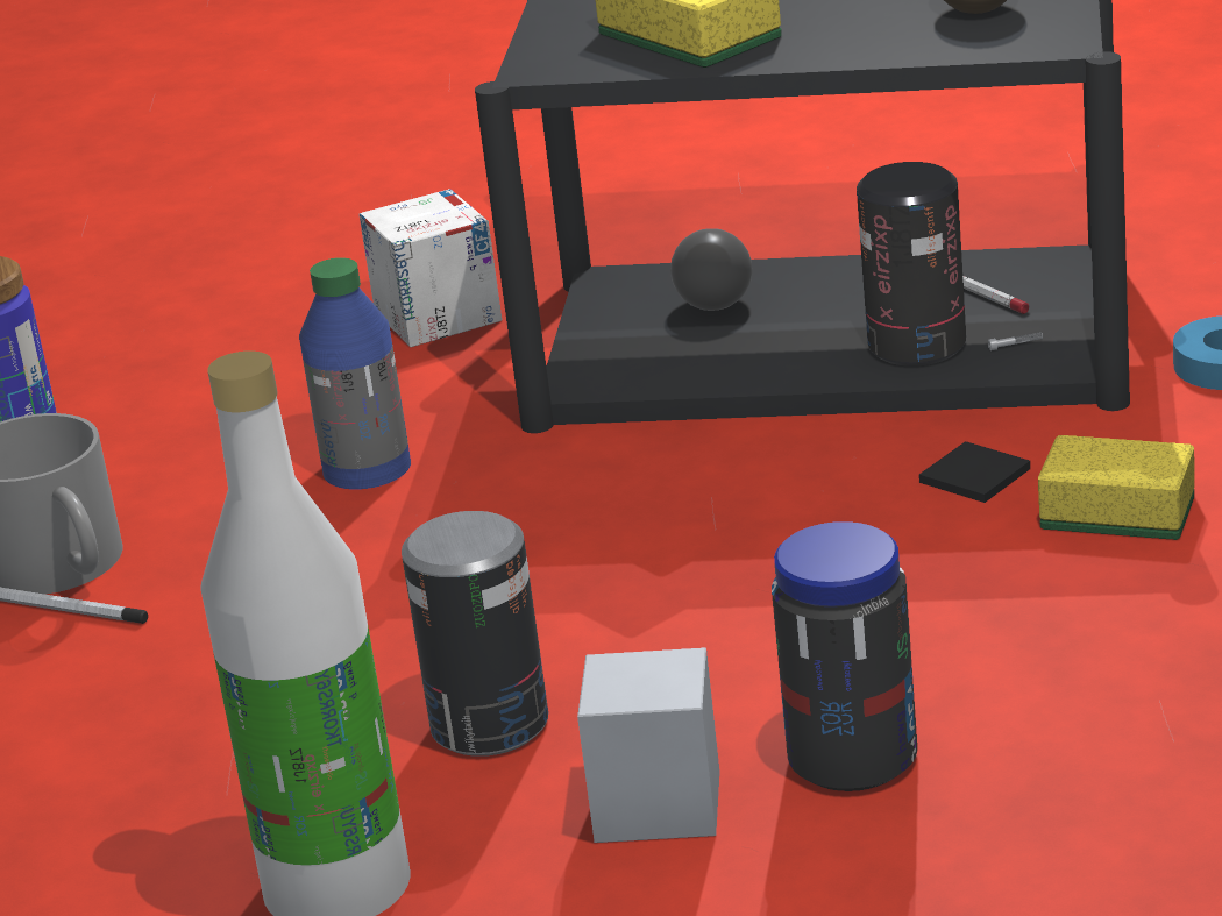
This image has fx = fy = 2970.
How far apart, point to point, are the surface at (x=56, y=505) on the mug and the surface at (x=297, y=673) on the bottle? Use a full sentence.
In the real scene, the surface at (x=56, y=505) on the mug and the surface at (x=297, y=673) on the bottle are separated by 43 centimeters, point to point.
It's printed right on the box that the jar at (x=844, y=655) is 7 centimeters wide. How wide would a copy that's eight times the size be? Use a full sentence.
That would be 56 centimeters.
